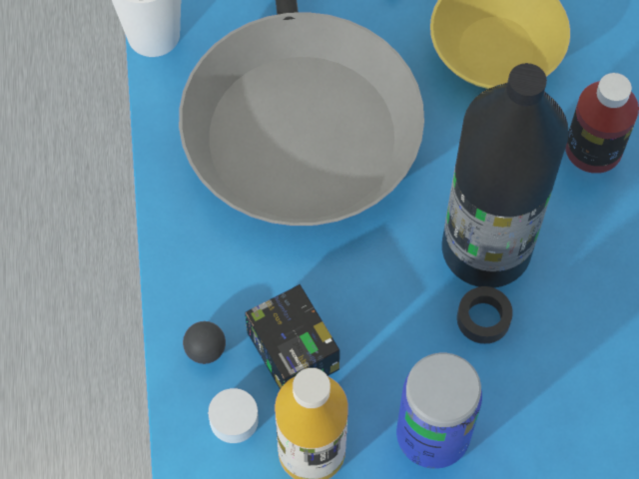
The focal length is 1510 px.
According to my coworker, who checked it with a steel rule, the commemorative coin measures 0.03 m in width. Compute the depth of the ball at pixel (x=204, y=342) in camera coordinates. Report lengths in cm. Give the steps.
True span ≈ 3.8 cm
Edge pixels: (183, 342), (225, 342)
Span in pixels = 225 − 183 = 42 px
Depth = focal length × true span ÷ span in pixels = 1510 × 3.8 ÷ 42 = 136.6 cm
